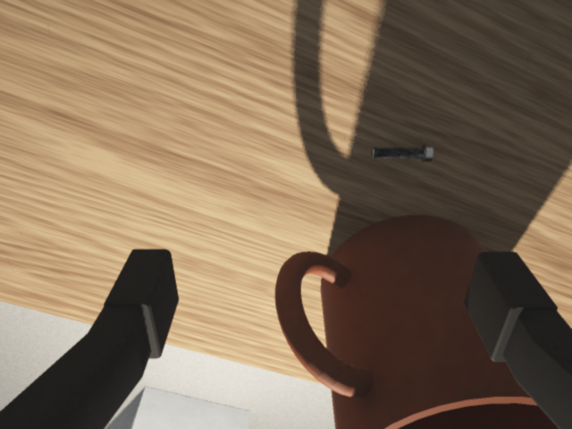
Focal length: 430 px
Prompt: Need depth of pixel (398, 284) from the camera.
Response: 17 centimeters.

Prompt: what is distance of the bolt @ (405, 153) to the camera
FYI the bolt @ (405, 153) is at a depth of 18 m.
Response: I think there's been a mix-up: it looks like 18.3 centimeters, not 18 m.

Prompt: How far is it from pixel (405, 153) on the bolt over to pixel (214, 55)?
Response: 8.8 centimeters.

